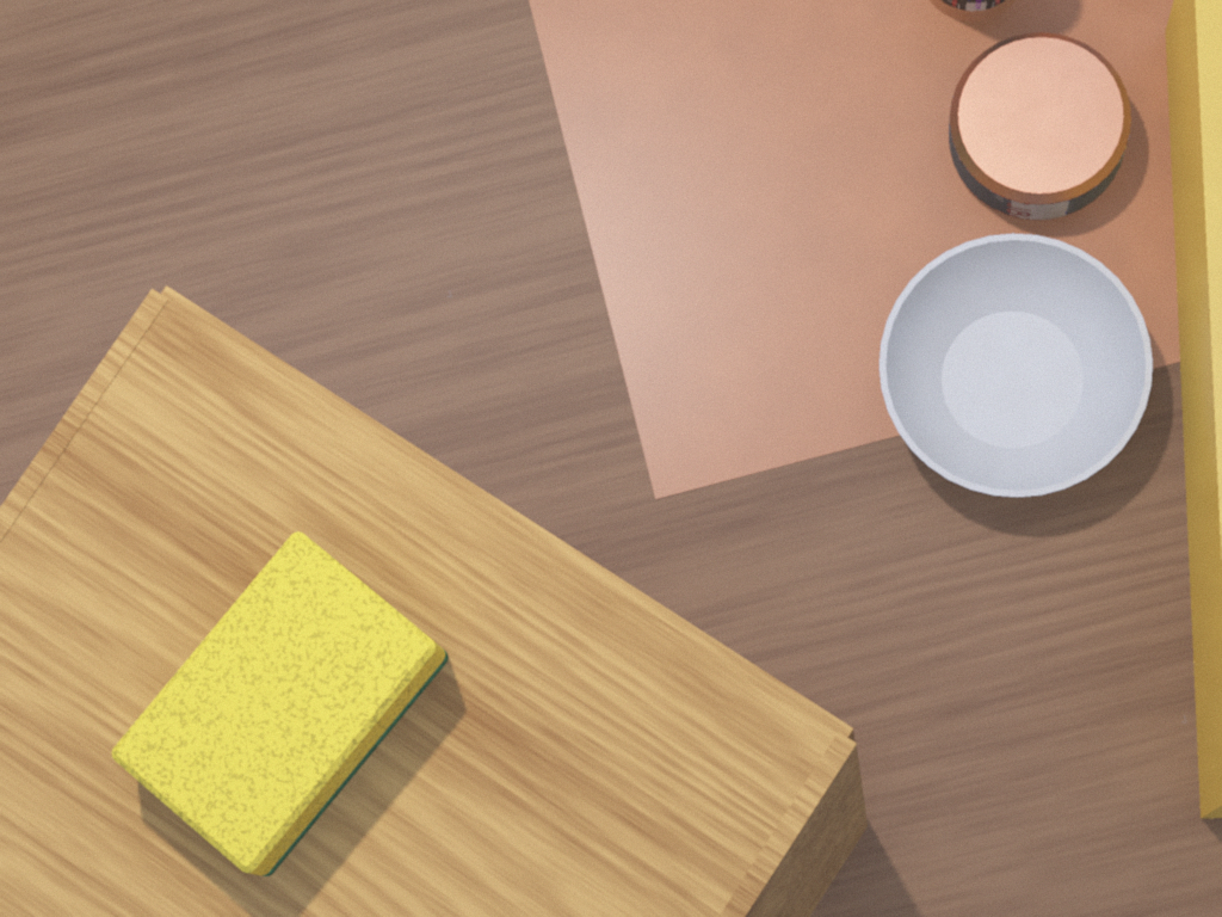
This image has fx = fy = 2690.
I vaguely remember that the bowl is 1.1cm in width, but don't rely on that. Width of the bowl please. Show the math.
Distance ≈ 124.9 cm
Edge pixels: (921, 270), (1110, 459)
Apparent span = √((1110 - 921)² + (459 - 270)²) = 267 px
True span = distance · apparent span / focal length = 124.9 · 267 / 2690 = 12.4 cm
